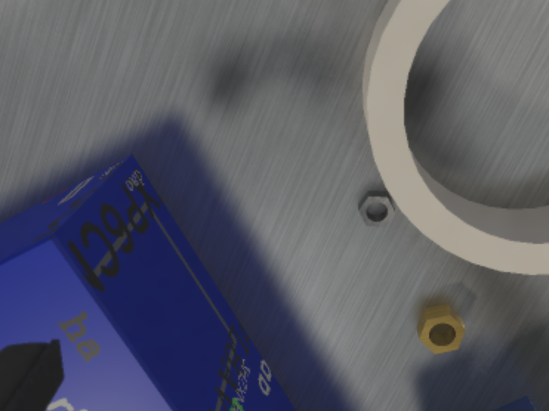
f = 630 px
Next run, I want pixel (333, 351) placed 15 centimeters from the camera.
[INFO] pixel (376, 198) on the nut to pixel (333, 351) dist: 6 centimeters.
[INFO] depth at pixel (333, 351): 21 centimeters.
